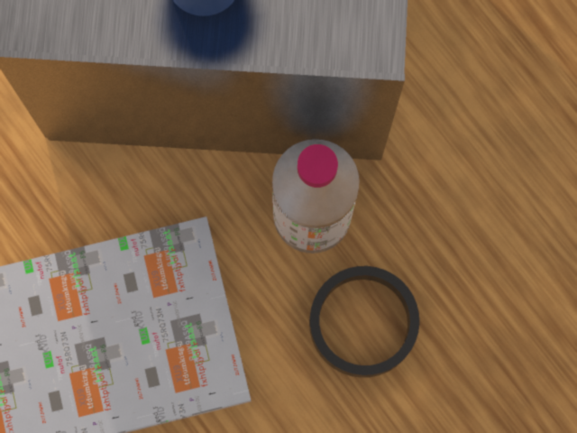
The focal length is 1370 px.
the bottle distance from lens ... 1031 millimetres
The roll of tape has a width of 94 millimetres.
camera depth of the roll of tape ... 1163 millimetres
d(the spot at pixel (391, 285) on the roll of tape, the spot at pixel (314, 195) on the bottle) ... 162 millimetres
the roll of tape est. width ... 94 millimetres
